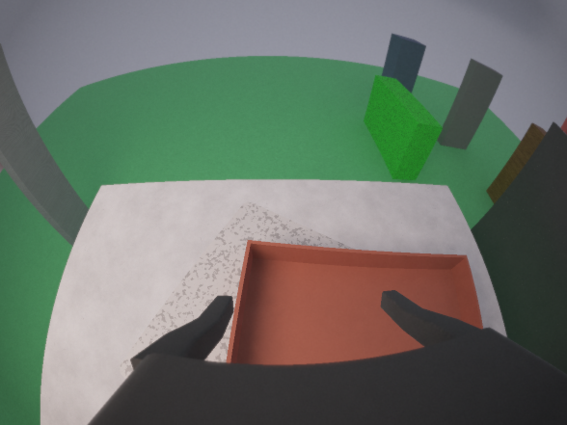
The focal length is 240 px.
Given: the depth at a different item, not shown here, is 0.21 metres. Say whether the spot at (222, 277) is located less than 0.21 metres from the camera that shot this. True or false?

false

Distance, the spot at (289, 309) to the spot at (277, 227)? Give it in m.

0.12 metres

